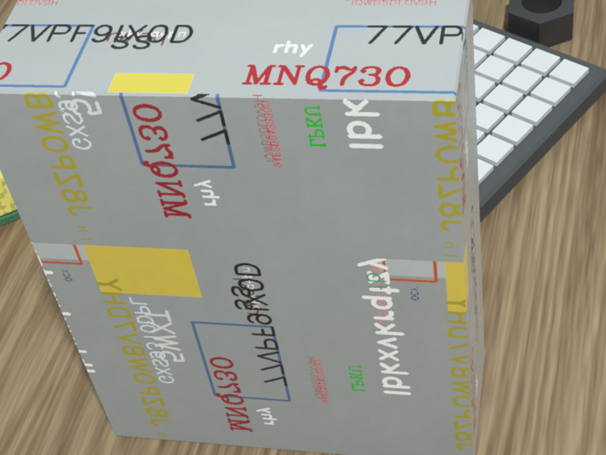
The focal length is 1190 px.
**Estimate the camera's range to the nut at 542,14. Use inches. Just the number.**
28.2

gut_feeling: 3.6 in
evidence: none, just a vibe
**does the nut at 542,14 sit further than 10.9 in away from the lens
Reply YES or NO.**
YES

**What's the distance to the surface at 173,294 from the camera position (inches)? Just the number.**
18.9

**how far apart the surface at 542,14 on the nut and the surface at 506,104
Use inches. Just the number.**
3.1

